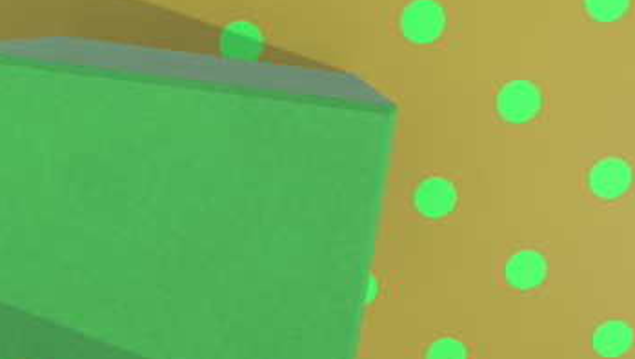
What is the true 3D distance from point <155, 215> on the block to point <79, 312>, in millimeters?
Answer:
~15 millimetres
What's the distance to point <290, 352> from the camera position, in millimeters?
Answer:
~80 millimetres
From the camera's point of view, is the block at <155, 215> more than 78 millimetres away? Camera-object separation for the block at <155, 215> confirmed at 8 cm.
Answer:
yes
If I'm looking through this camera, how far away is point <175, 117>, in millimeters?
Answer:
~78 millimetres
